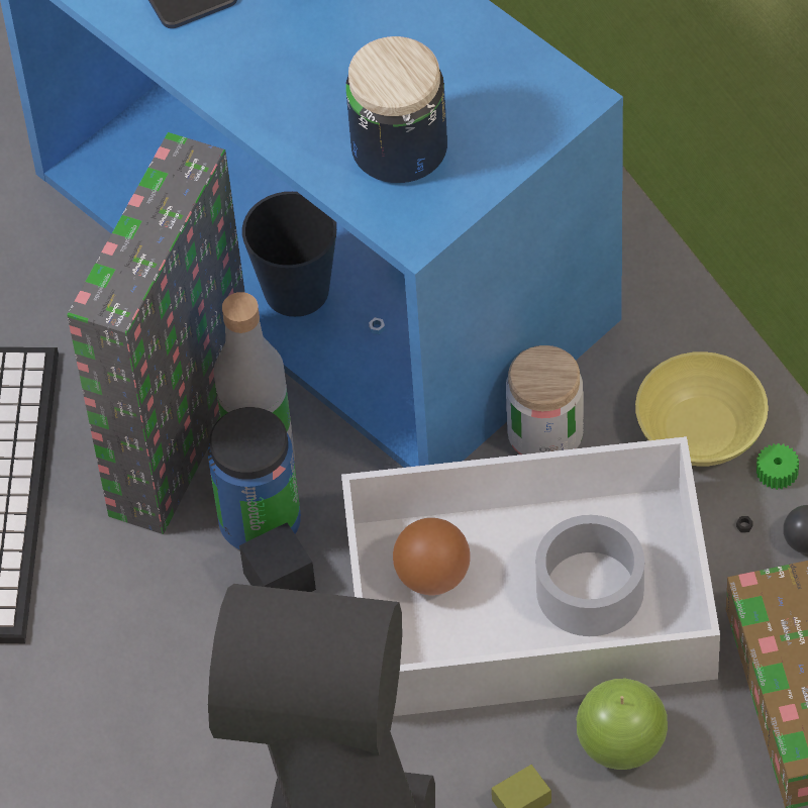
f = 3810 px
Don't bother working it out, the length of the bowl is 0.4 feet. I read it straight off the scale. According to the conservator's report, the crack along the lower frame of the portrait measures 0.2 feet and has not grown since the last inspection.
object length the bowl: 0.4 feet
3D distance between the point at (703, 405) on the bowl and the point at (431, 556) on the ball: 1.1 feet
